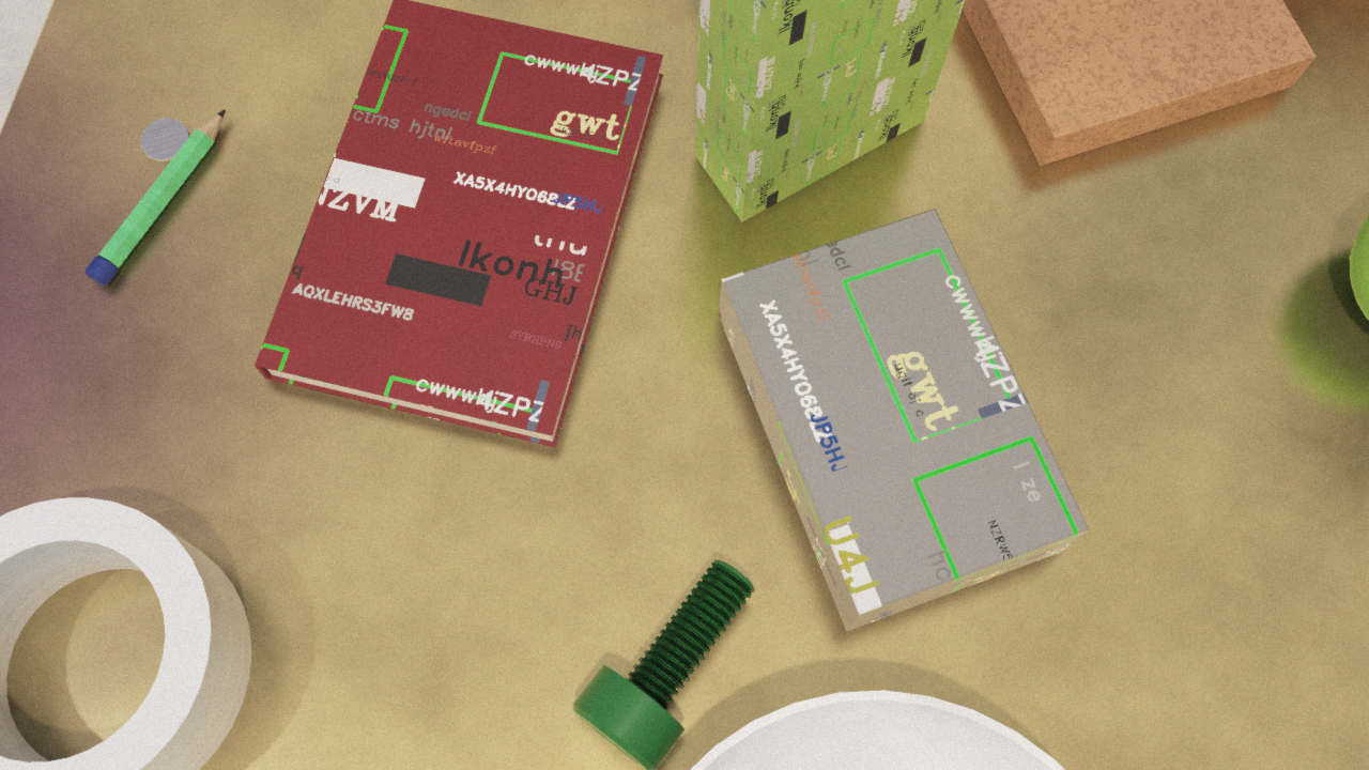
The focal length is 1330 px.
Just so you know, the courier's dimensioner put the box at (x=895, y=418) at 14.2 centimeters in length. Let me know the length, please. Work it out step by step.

Real size ≈ 14.2 cm (your figure)
No estimate is needed, so the answer is 14.2 cm.
